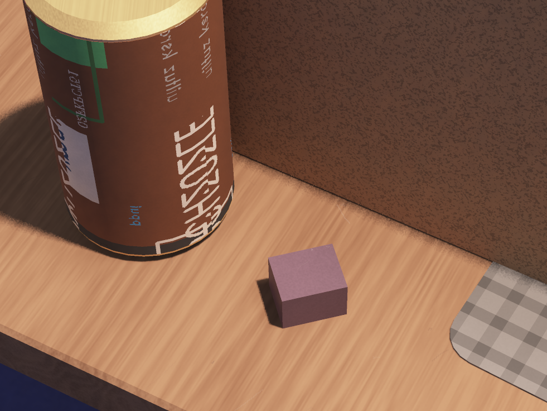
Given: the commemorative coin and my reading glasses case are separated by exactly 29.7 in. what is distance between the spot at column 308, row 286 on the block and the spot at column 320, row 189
2.4 in
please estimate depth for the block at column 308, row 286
20.4 in
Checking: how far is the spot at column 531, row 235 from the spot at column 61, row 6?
7.3 in
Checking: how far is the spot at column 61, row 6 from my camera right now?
18.1 in
